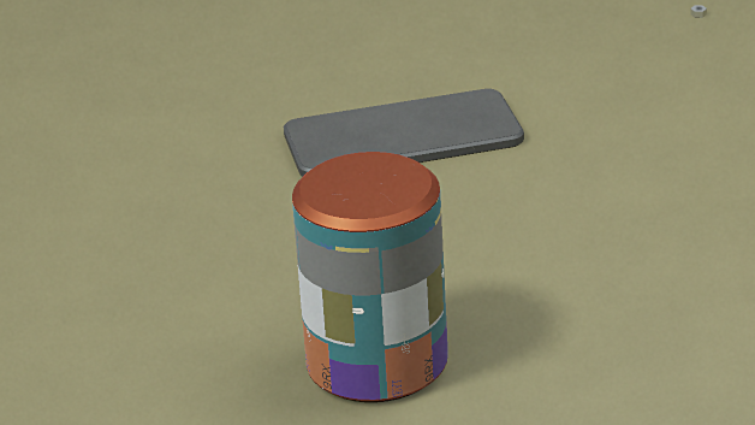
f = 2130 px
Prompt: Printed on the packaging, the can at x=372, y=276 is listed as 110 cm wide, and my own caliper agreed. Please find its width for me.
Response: 110 cm can't be right. It looks like about 7.2 cm.

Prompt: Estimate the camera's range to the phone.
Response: 132.6 cm

